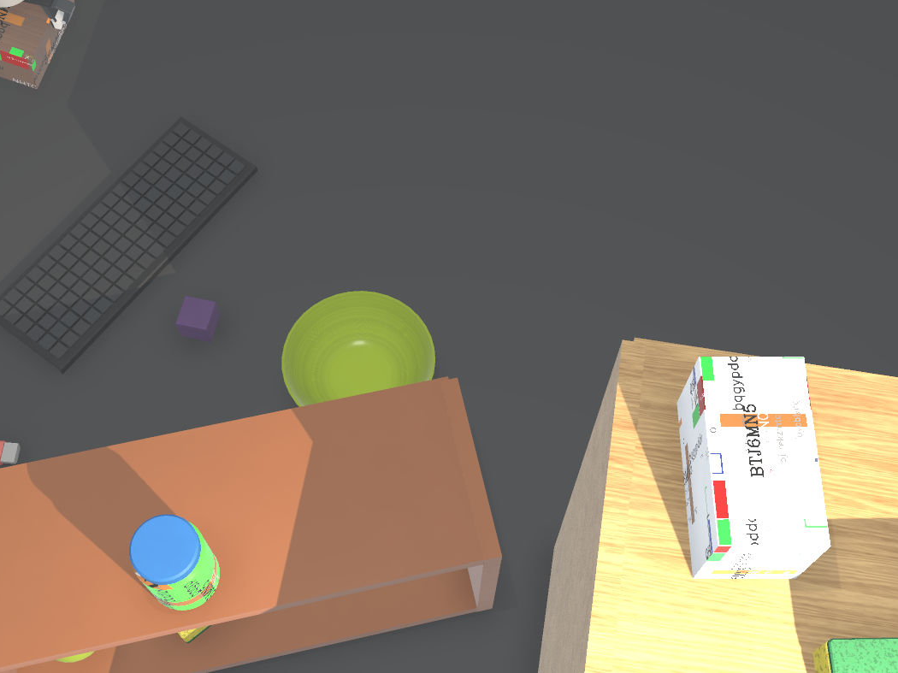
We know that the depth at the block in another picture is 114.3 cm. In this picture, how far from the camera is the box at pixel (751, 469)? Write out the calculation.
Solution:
True size ≈ 14.3 cm
Opposite edges: (742, 357), (763, 578)
Apparent size = √((763 − 742)² + (578 − 357)²) = 222 px
Focal length ≈ 1220 px
Depth = focal length × true size ÷ apparent size = 1220 × 14.3 ÷ 222 = 78.6 cm
